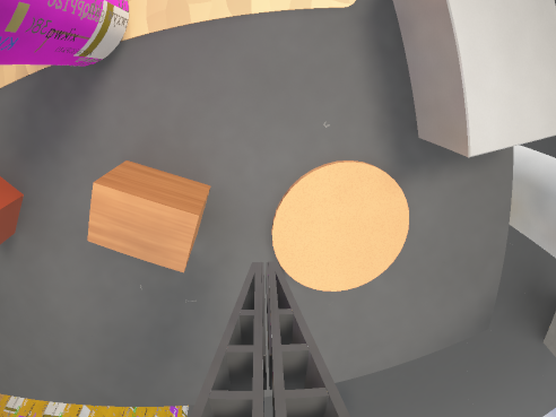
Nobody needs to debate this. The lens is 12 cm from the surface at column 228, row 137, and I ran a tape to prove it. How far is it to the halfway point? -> 6 cm
